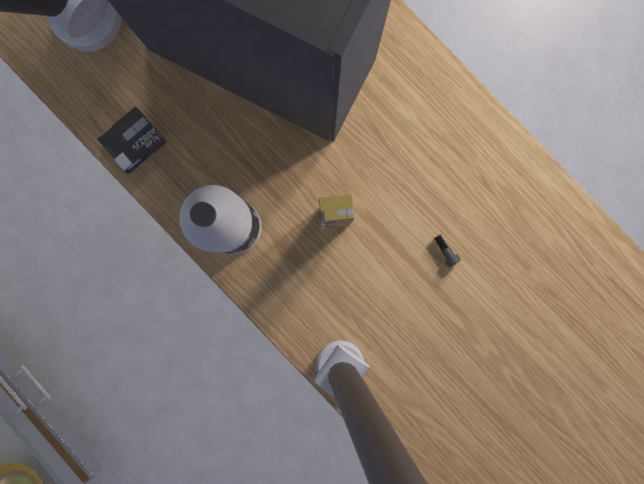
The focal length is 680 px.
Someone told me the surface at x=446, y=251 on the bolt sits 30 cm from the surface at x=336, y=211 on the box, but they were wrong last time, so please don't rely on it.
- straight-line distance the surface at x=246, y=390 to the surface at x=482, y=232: 116 cm.
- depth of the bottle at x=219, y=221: 85 cm.
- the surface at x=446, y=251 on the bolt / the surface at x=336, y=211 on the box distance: 25 cm.
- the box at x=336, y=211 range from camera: 95 cm.
